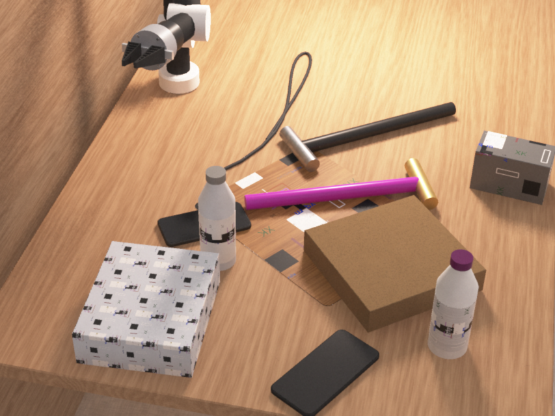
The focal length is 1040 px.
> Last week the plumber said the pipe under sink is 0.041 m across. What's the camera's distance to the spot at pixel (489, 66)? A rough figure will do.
~2.1 m
